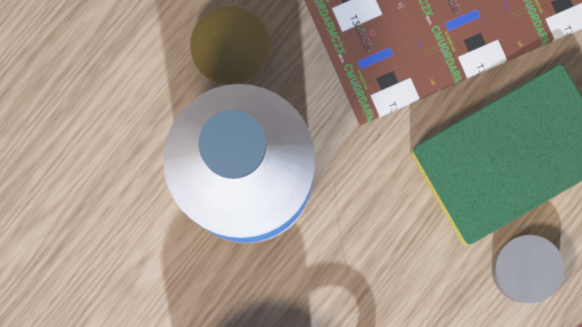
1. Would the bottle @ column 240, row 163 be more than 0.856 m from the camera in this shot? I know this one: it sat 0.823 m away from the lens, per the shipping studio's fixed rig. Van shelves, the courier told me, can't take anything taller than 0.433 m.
No.
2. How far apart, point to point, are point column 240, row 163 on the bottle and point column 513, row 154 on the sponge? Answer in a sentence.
It comes to 0.275 m.
